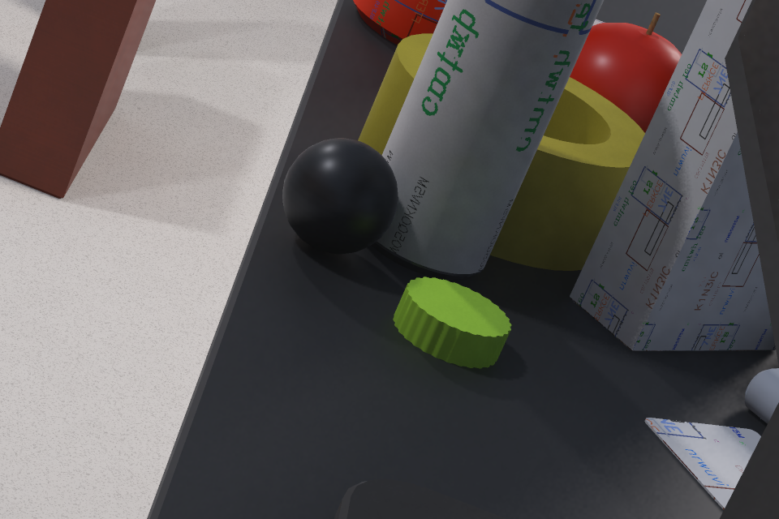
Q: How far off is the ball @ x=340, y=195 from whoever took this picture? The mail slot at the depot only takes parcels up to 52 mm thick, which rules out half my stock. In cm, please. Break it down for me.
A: True size ≈ 4.2 cm
Endpoints: (282, 195), (398, 195)
Size in the image = 398 − 282 = 116 px
Focal length ≈ 2560 px
Depth = focal length × true size ÷ size in the image = 2560 × 4.2 ÷ 116 = 92.7 cm
